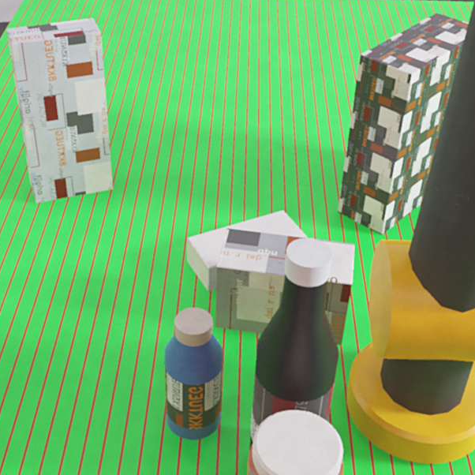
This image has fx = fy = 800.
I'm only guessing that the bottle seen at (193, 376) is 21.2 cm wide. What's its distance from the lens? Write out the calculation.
True size ≈ 4.6 cm
Endpoints: (165, 374), (222, 374)
Apparent size = 222 - 165 = 57 px
Distance from the camera = focal length * true size / apparent size = 800 * 4.6 / 57 = 64.6 cm
